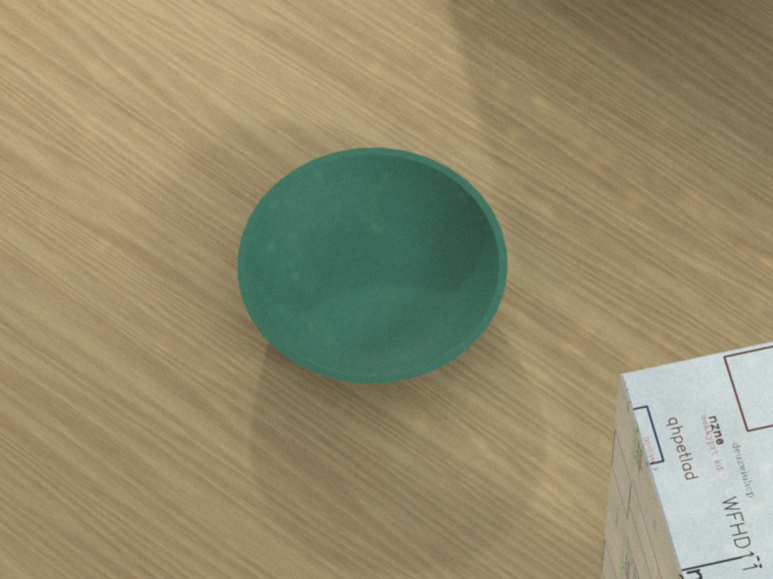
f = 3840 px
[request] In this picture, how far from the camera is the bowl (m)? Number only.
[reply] 1.38
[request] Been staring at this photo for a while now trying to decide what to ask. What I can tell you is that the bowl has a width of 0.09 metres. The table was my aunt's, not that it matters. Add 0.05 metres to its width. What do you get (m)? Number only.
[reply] 0.14
